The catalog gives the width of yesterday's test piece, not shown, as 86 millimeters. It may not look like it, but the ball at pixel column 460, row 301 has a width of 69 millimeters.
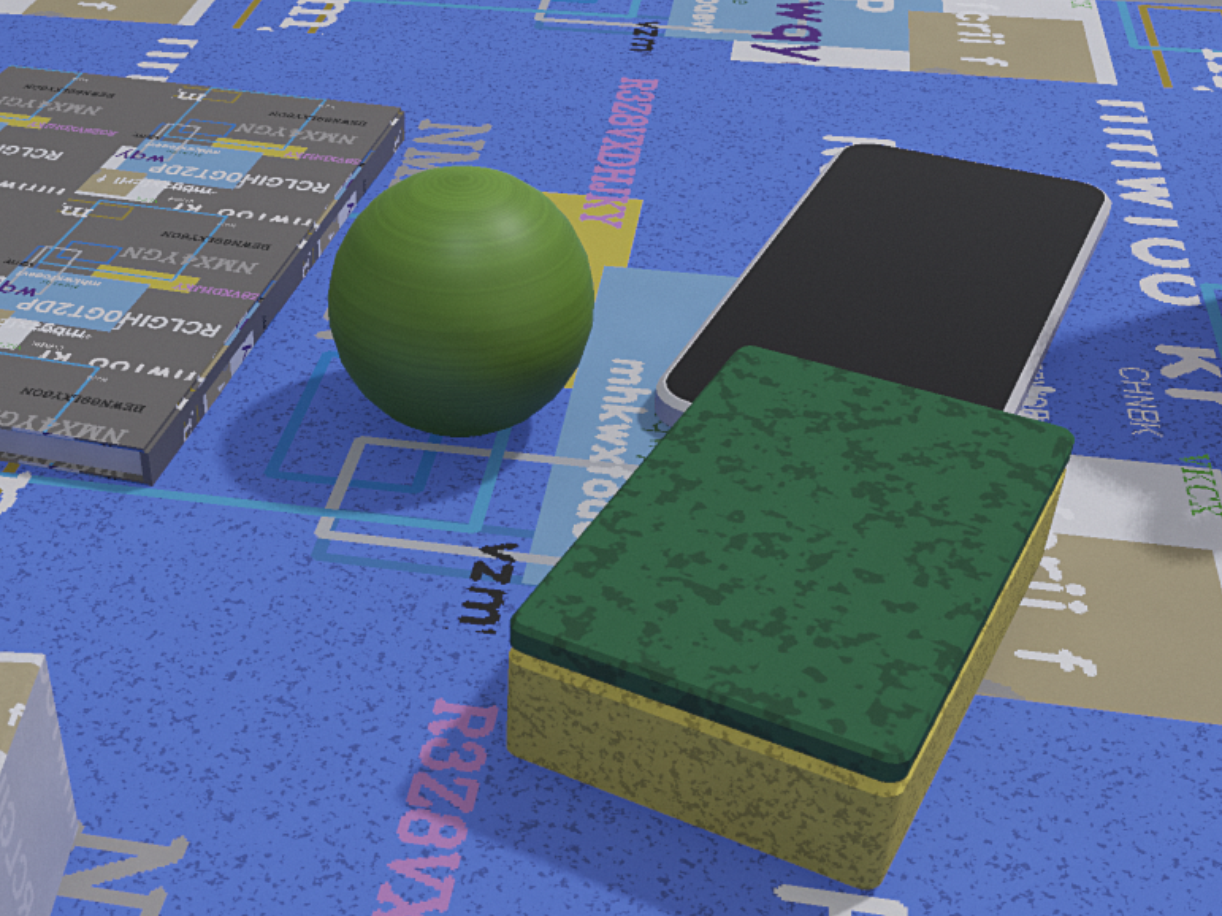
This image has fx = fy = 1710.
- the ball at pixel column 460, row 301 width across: 69 millimeters.
